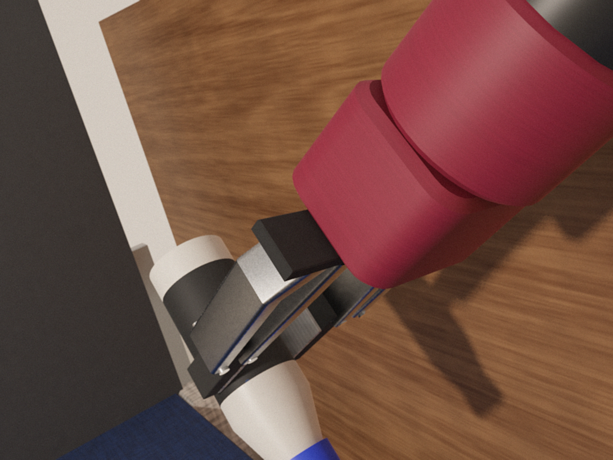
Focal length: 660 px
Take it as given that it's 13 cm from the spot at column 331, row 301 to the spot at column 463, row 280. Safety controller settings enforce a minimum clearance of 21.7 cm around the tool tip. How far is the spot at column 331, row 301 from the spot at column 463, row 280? 13 cm
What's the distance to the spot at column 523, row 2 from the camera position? around 14.8 cm
